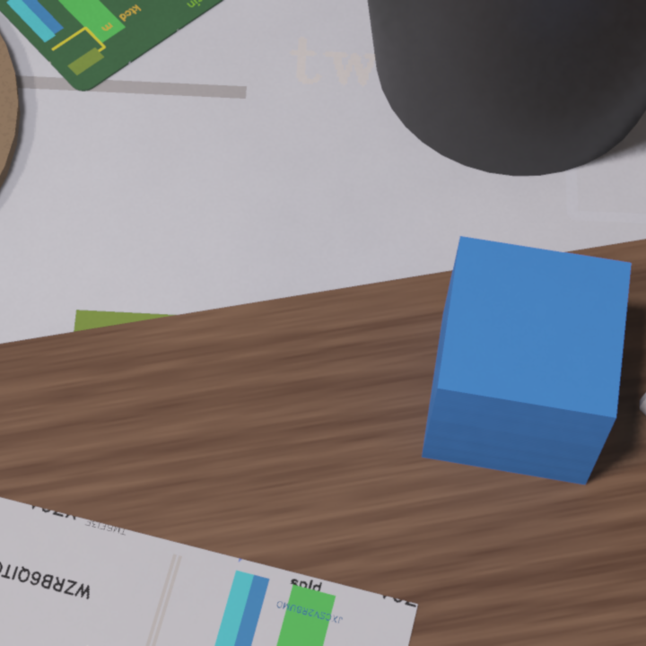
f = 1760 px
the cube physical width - 3 cm
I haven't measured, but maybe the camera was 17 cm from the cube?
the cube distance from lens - 33 cm
